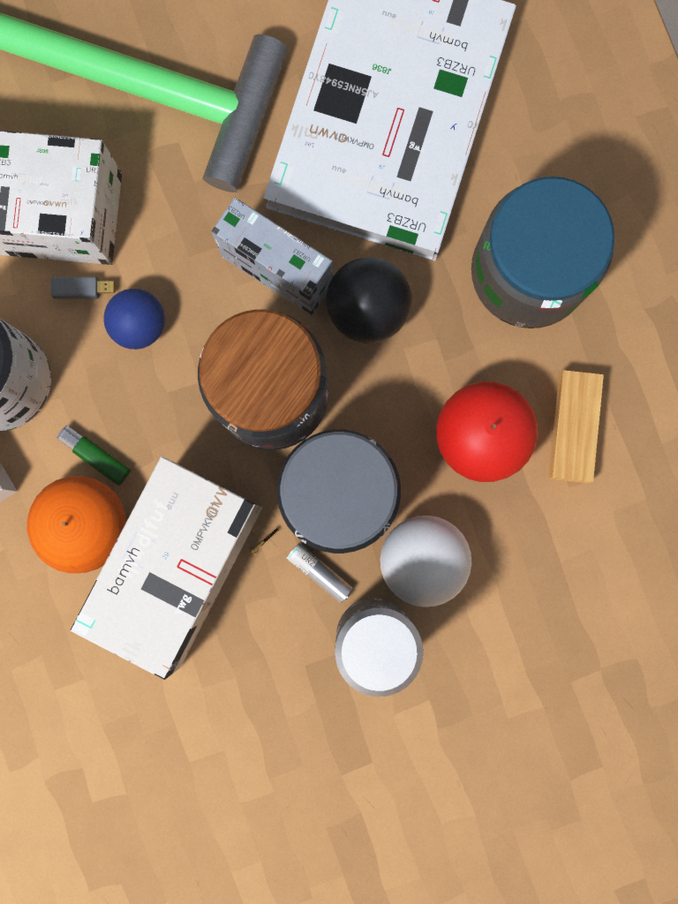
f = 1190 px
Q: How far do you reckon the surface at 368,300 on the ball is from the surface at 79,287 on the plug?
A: about 21.1 centimeters
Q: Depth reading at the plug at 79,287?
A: about 85 centimeters
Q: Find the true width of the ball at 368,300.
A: about 5.7 centimeters
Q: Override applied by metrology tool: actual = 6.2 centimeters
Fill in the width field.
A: 6.2 centimeters
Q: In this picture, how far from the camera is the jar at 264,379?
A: about 78.6 centimeters
